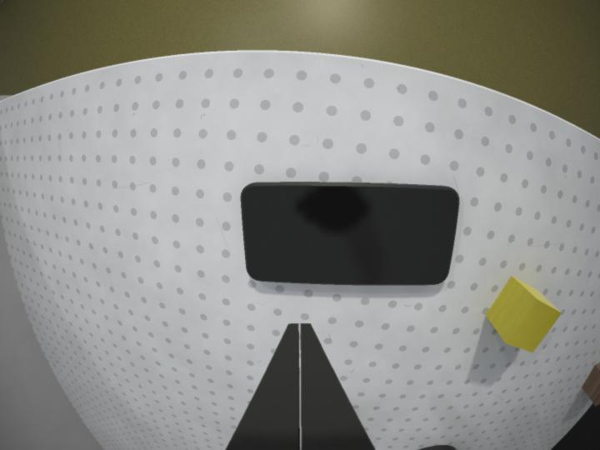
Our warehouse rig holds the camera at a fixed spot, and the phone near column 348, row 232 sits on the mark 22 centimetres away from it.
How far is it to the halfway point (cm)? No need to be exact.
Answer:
11 centimetres
